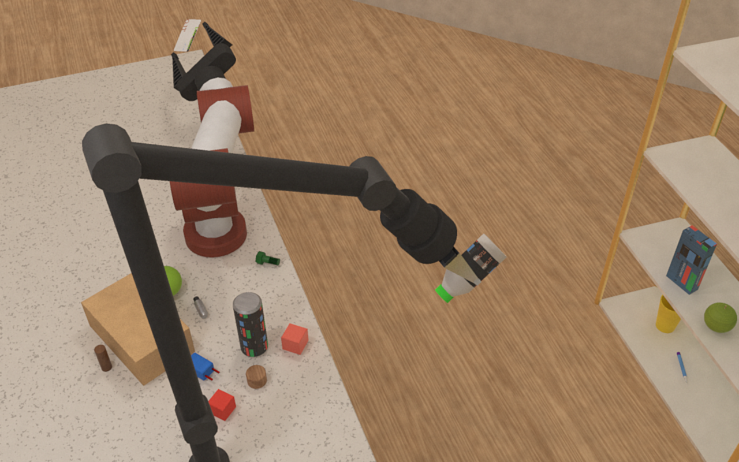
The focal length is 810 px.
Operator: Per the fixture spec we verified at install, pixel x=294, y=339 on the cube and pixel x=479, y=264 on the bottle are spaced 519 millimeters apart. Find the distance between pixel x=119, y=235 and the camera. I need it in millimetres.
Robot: ~1149 millimeters
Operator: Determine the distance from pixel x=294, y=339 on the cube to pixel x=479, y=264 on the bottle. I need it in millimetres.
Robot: 519 millimeters
